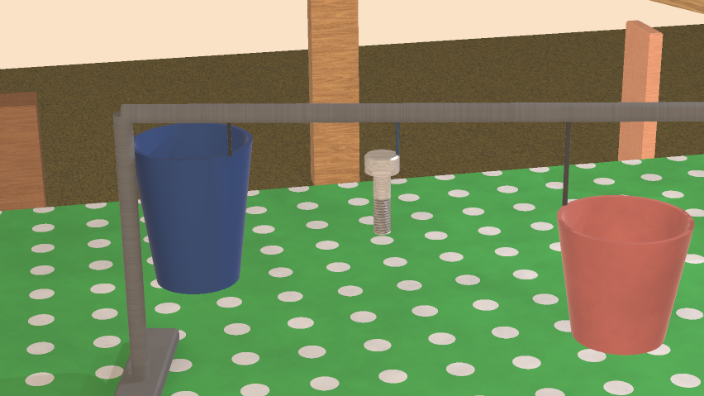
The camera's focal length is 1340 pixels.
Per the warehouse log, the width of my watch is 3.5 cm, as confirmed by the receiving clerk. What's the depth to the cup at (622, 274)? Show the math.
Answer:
Physical size ~ 7.2 cm
Edges: (564, 274), (681, 274)
Apparent size = 681 - 564 = 117 px
Depth = focal length * physical size / apparent size = 1340 * 7.2 / 117 = 82.5 cm
